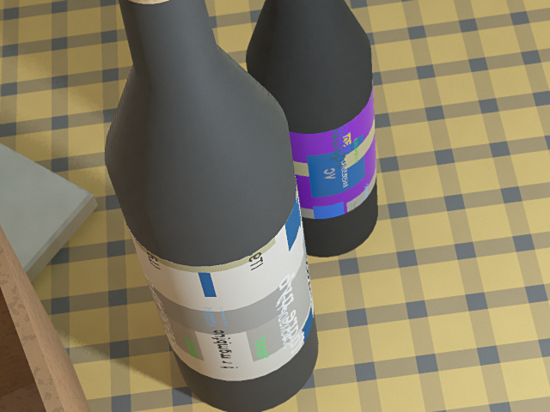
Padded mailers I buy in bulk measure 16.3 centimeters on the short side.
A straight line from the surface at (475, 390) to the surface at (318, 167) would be 14.2 centimeters long.
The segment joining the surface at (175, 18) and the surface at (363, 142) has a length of 20.9 centimeters.
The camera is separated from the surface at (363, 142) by 60.6 centimeters.
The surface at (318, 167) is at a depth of 60.5 centimeters.
